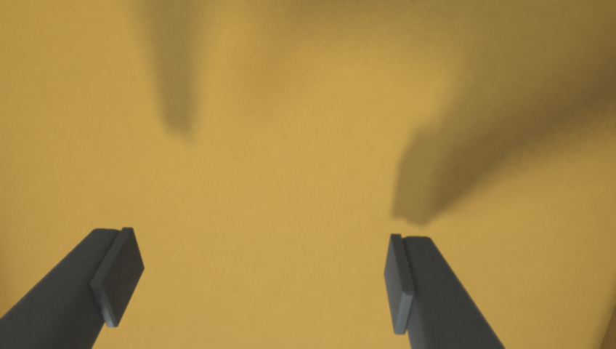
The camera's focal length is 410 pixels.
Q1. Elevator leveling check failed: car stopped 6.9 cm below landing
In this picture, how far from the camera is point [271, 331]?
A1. 12.3 cm from the camera.

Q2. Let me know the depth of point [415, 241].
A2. About 8.5 cm.

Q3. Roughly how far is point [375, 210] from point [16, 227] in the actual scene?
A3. Somewhere around 12.5 cm.

